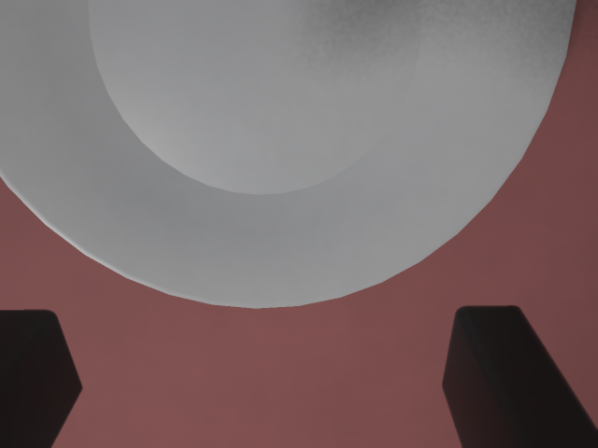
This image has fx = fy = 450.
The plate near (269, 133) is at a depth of 201 millimetres.
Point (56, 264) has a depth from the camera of 231 millimetres.
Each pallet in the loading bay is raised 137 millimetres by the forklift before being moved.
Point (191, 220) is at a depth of 211 millimetres.
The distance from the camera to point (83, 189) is 197 millimetres.
